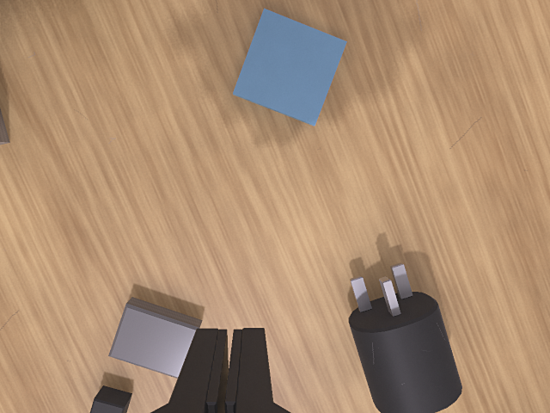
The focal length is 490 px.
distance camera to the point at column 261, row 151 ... 10.2 inches
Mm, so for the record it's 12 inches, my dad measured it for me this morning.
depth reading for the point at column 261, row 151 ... 12 inches
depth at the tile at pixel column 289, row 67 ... 11.6 inches
